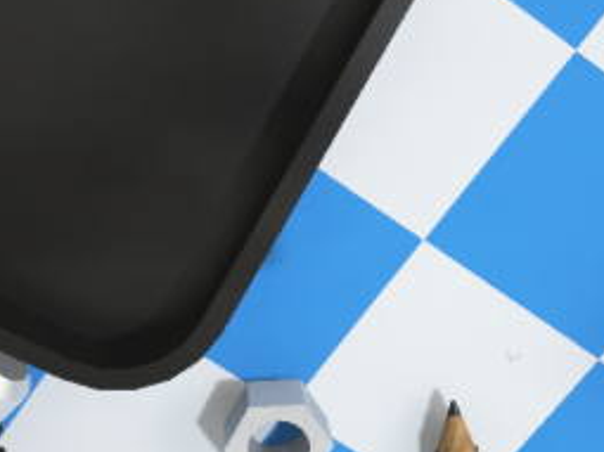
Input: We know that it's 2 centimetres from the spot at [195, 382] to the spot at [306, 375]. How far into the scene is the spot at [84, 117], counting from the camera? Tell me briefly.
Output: The distance between the lens and the spot at [84, 117] is 13.3 centimetres.
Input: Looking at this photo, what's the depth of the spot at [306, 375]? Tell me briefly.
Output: The range from the camera to the spot at [306, 375] is 15.5 centimetres.
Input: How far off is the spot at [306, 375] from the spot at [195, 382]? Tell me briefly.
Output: Going straight from the spot at [195, 382] to the spot at [306, 375] covers 2 centimetres.
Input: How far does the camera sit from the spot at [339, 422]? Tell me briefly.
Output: The camera sees the spot at [339, 422] at a depth of 15.9 centimetres.
